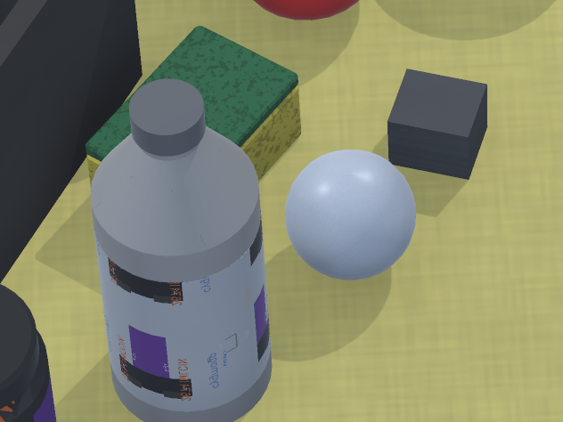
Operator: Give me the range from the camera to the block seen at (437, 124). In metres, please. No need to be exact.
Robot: ~1.9 meters.
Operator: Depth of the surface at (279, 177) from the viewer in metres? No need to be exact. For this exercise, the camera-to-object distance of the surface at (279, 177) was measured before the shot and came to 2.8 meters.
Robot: 2.8 meters.
